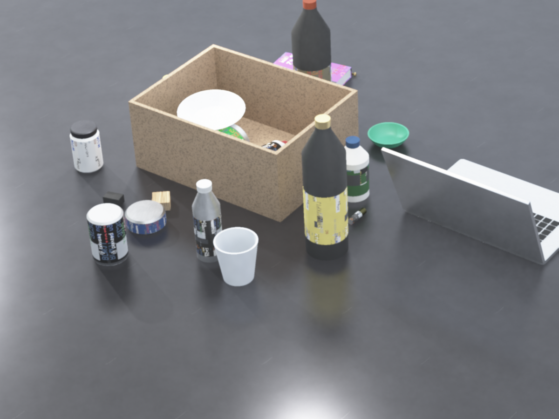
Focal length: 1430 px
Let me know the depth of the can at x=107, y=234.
9.4 ft
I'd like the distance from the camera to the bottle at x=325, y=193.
9.2 ft
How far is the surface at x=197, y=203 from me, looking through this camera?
9.3 ft
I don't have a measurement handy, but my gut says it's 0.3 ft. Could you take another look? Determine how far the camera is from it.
9.3 ft
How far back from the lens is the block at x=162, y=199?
10.1 ft
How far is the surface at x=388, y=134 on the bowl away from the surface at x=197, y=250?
2 ft
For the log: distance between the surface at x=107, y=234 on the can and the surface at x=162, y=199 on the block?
0.8 ft
